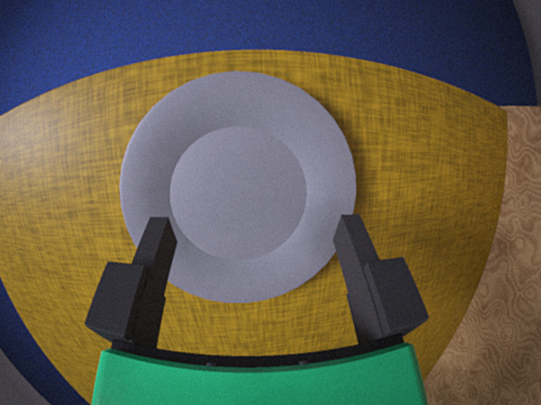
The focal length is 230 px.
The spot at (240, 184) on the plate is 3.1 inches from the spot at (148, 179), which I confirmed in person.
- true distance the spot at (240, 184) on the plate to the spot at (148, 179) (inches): 3.1
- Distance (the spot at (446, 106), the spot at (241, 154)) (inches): 10.2
